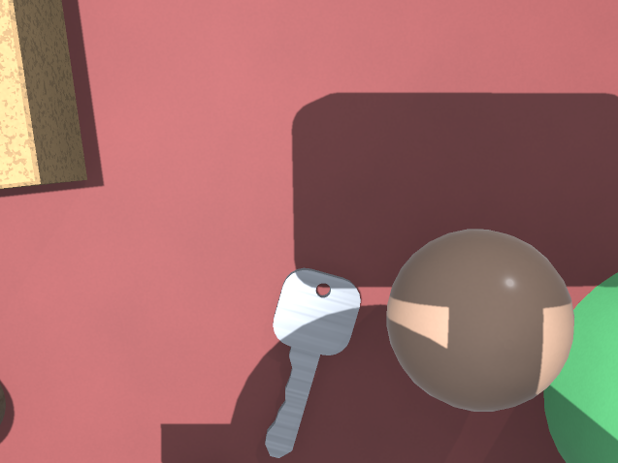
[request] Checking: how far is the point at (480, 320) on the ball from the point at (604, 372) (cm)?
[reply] around 4.1 centimeters
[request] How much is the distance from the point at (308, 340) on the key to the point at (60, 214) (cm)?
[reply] around 7.4 centimeters
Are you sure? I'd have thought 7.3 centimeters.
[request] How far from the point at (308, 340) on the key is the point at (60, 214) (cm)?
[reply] around 7.4 centimeters
